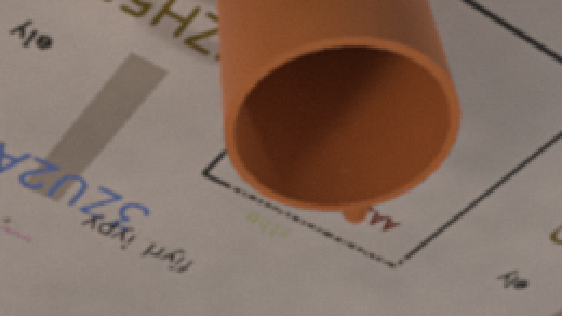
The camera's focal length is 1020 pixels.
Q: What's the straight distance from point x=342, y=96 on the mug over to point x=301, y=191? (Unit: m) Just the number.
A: 0.05
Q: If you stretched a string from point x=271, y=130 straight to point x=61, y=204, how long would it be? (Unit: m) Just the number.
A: 0.152
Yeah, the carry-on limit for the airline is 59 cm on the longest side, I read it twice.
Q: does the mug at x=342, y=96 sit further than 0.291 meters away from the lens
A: yes
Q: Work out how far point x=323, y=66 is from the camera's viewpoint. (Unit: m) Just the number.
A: 0.378
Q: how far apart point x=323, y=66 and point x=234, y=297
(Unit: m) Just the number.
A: 0.173
